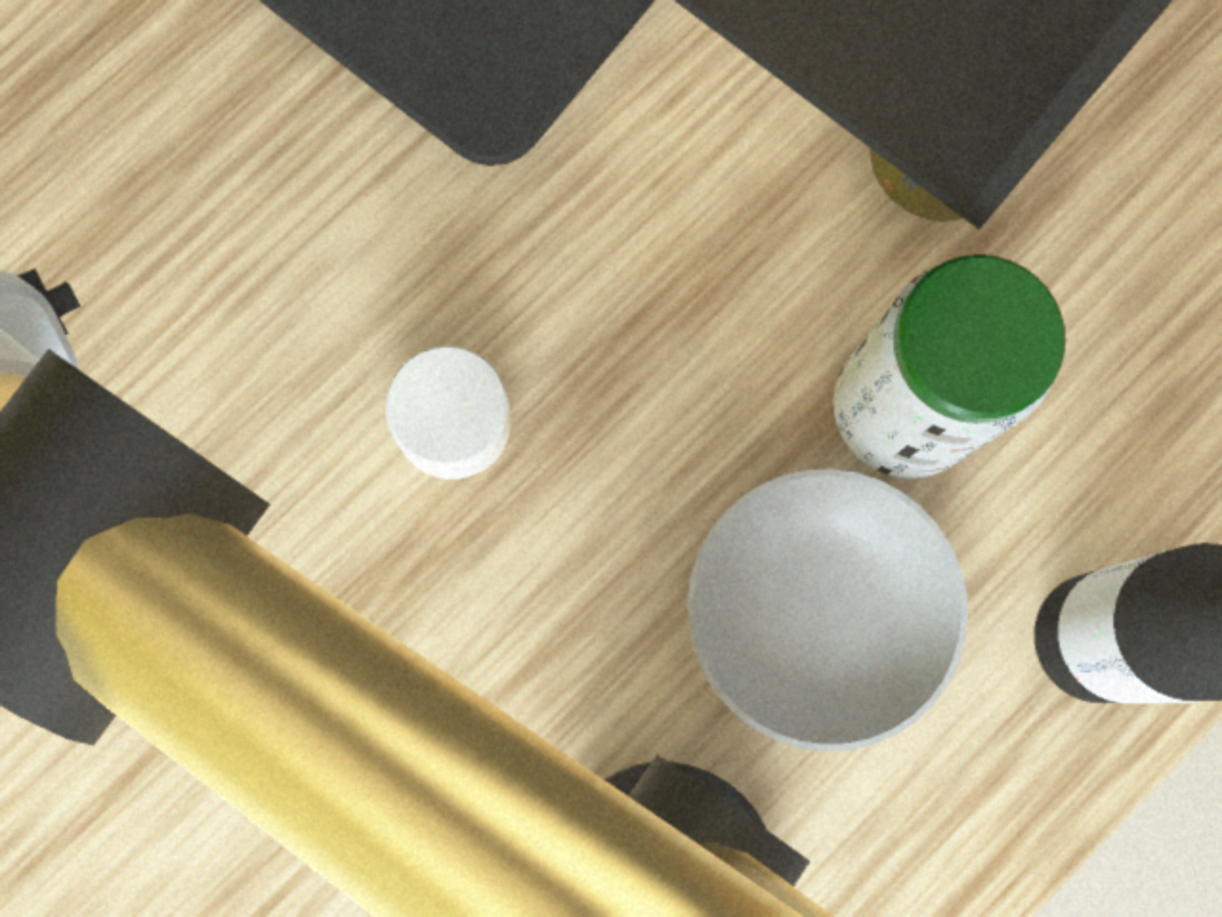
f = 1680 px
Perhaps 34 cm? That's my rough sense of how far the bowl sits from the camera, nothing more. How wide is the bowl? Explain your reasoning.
Distance ≈ 74.6 cm
Edges: (688, 610), (967, 610)
Size in the image = 967 − 688 = 279 px
Real size = distance × size in the image / focal length = 74.6 × 279 / 1680 = 12.4 cm
